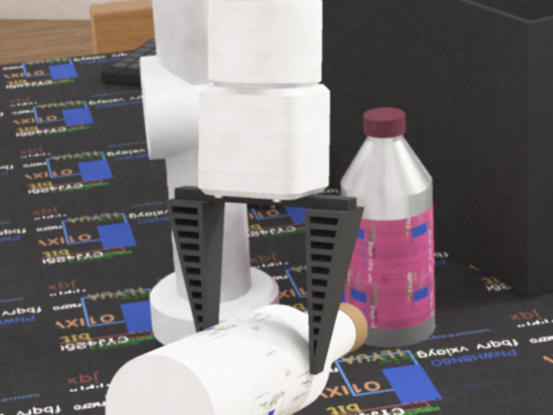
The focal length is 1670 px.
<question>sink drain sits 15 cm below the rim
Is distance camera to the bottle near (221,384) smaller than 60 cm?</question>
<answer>No</answer>
